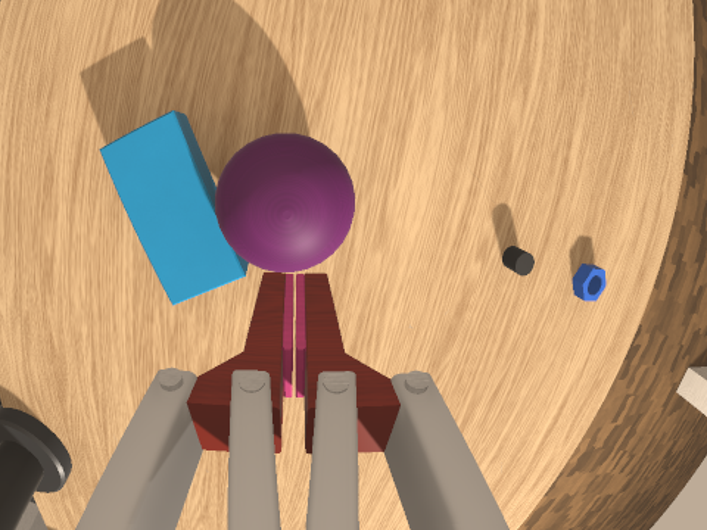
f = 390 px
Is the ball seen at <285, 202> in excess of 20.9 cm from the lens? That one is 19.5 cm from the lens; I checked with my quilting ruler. No
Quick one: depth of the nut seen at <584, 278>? Roughly 34.3 cm
